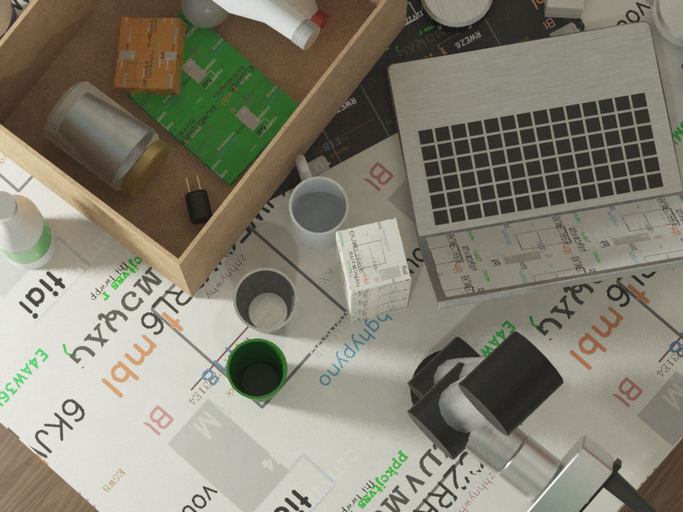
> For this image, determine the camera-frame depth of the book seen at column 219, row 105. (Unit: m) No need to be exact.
About 2.8 m.
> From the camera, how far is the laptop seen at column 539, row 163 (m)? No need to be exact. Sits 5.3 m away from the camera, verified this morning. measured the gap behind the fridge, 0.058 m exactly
The answer is 5.3 m.
